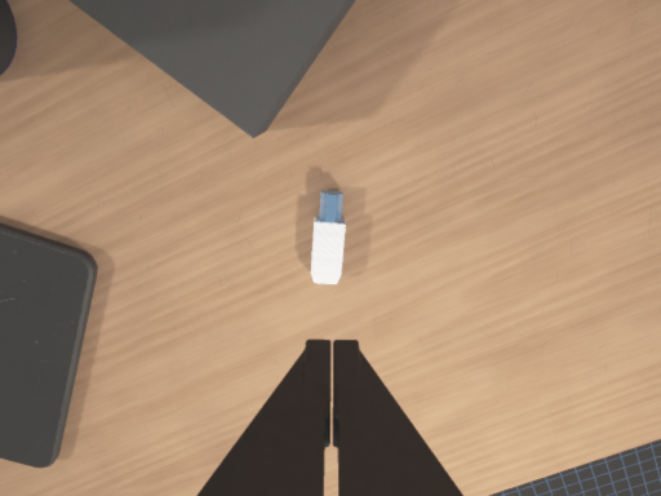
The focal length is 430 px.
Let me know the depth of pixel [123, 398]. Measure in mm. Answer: about 272 millimeters
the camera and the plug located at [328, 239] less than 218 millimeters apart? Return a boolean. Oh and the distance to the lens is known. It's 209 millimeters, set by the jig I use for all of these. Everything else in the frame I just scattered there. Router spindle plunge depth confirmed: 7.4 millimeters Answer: true
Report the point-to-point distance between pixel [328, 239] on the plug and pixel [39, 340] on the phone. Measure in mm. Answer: about 167 millimeters
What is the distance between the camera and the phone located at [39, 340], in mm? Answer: about 231 millimeters
